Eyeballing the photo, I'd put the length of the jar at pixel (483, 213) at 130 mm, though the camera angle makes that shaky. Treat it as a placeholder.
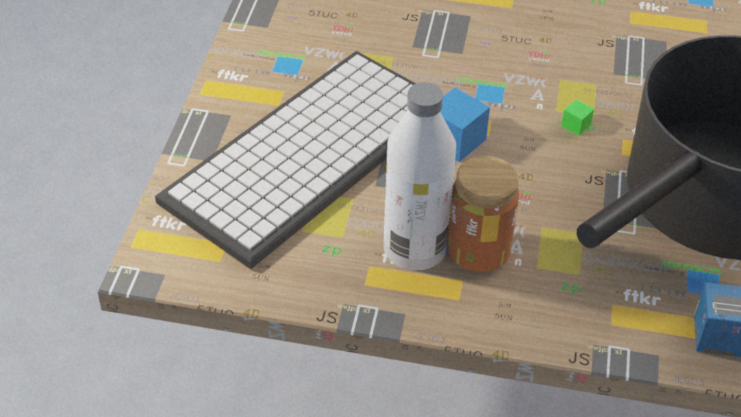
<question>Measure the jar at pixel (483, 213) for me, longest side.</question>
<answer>approx. 108 mm</answer>
